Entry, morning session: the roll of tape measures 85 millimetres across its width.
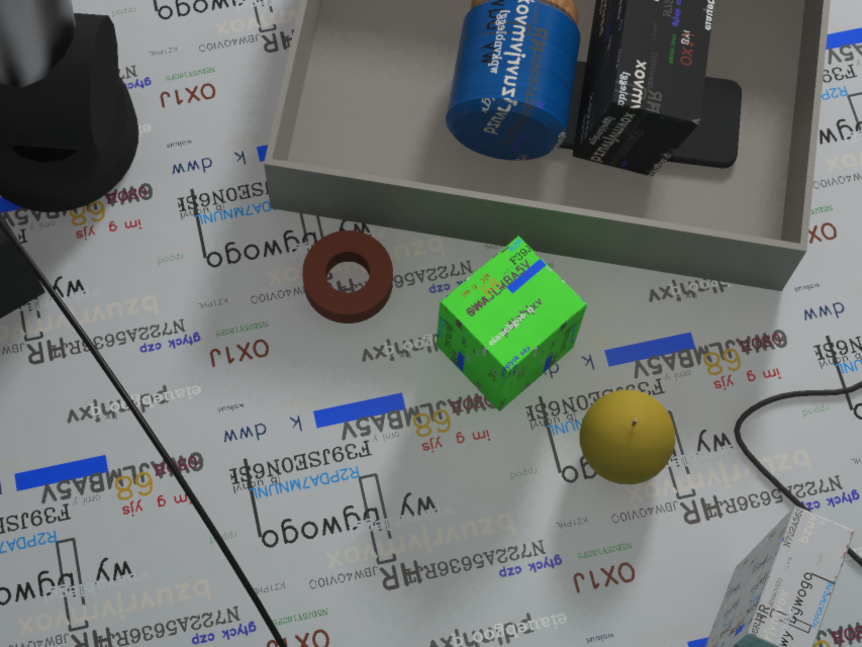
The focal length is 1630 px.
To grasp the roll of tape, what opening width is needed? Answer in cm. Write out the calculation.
True size = 8.5 cm, as given
No estimate is needed, so the answer is 8.5 cm.
